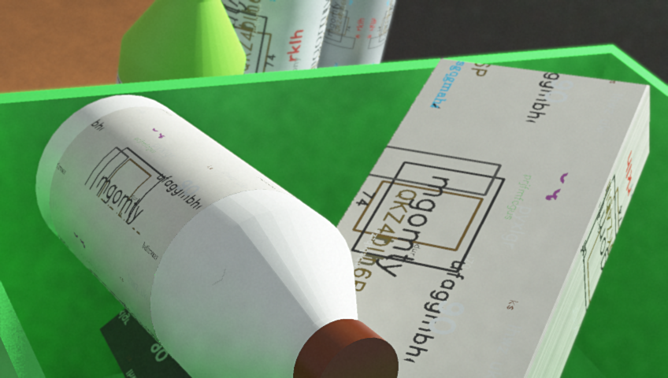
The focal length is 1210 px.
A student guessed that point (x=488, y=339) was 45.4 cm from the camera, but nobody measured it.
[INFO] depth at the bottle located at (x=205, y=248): 38.2 cm.
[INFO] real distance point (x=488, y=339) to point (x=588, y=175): 9.2 cm.
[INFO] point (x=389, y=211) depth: 48.4 cm.
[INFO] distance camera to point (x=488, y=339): 42.5 cm.
